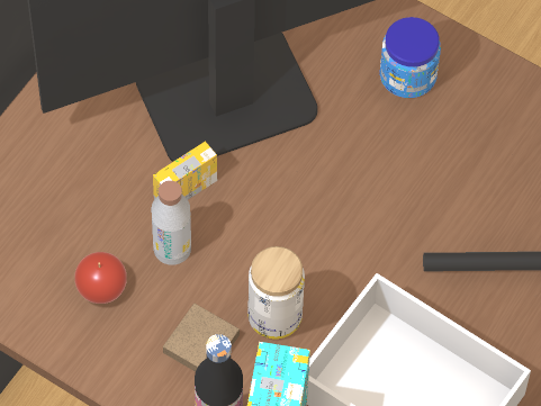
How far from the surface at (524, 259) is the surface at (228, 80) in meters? 0.46 m.
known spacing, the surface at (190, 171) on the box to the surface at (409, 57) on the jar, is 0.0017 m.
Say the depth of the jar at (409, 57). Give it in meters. 3.38 m.
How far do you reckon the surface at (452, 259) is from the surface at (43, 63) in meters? 0.6 m.
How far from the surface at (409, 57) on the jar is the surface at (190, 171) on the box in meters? That 0.0017 m doesn't fit this picture. I'd estimate 0.34 m.
